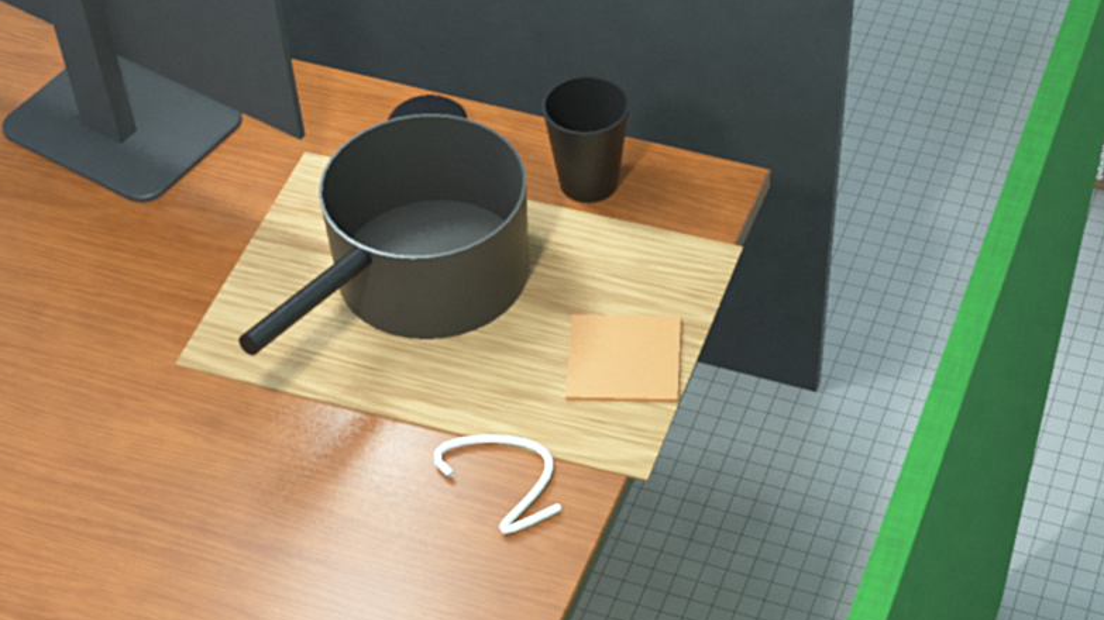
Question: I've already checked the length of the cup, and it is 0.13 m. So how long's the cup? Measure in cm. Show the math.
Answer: True size = 13.0 cm (your figure)
No estimate is needed, so the answer is 13.0 cm.
